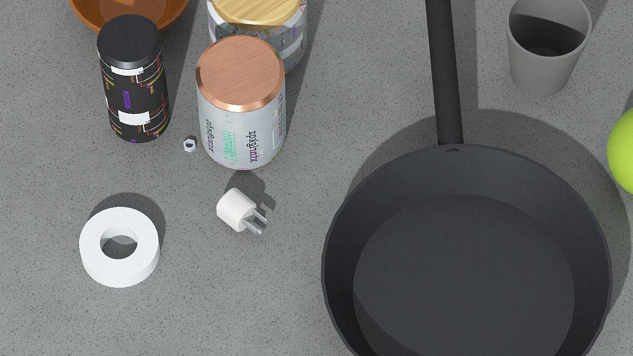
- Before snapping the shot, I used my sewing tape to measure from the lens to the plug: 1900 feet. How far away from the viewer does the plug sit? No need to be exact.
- It looks closer to 6 feet, so I'd double-check that 1900 feet.
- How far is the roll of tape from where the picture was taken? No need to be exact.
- 6 feet
